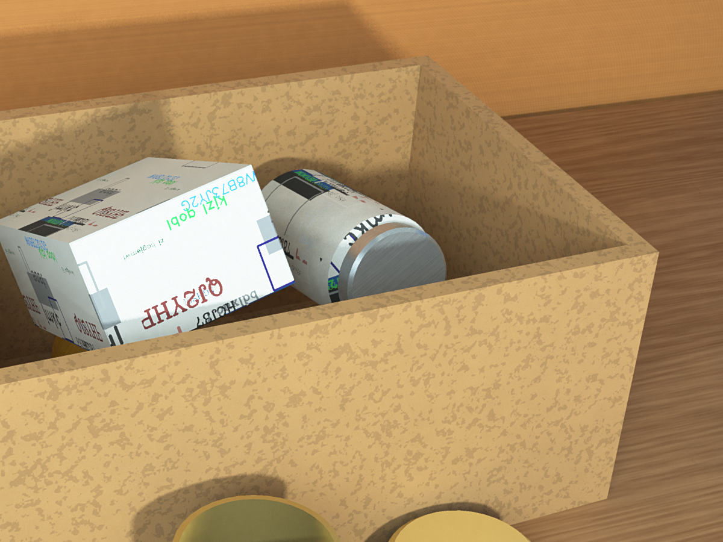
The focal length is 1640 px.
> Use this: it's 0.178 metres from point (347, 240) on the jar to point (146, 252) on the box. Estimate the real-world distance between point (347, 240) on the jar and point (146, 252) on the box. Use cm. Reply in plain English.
The segment joining point (347, 240) on the jar and point (146, 252) on the box has a length of 17.8 centimetres.
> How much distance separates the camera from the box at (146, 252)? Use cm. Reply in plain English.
Along the camera's viewing axis, the box at (146, 252) is 95.2 centimetres out.
